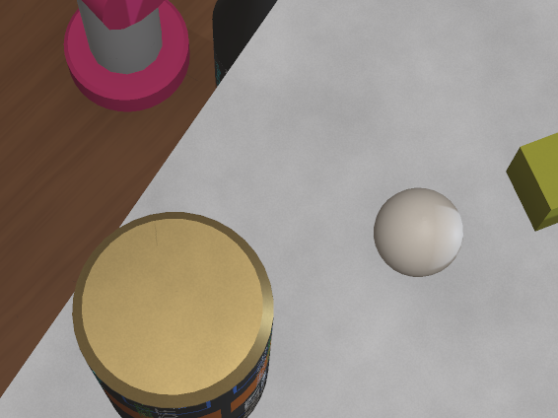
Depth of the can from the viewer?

The can sits about 45.1 centimetres away.

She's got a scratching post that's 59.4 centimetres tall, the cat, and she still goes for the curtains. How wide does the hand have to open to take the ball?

About 3.9 centimetres.

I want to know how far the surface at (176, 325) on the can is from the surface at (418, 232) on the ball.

approx 13.5 centimetres

